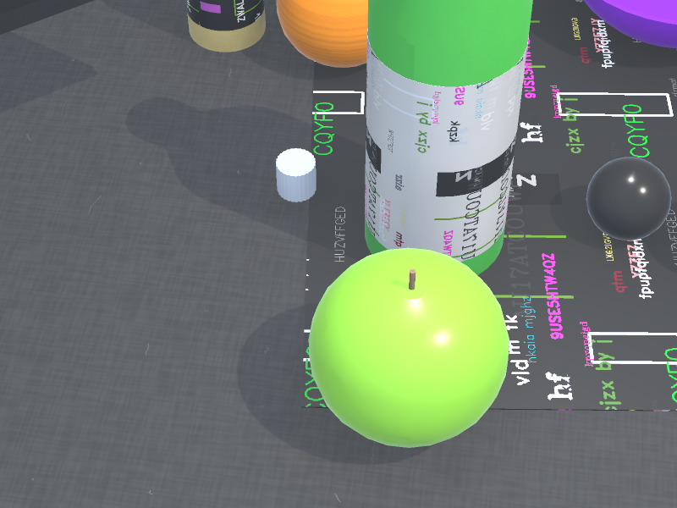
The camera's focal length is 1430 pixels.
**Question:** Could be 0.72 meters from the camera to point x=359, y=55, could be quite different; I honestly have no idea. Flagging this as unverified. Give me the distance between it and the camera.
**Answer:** 0.748 meters.

